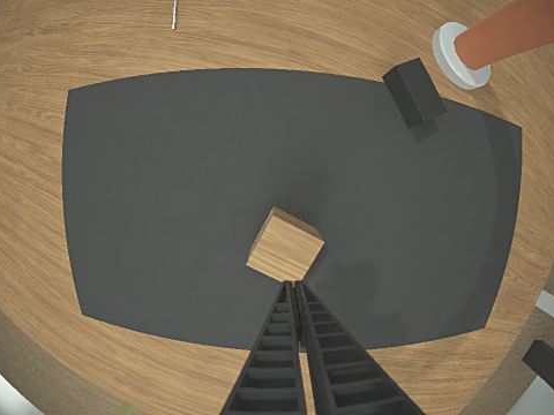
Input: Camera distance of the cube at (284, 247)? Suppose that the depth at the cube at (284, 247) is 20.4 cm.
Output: Depth: 20.4 cm.
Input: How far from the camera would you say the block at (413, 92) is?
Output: 19.5 cm from the camera.
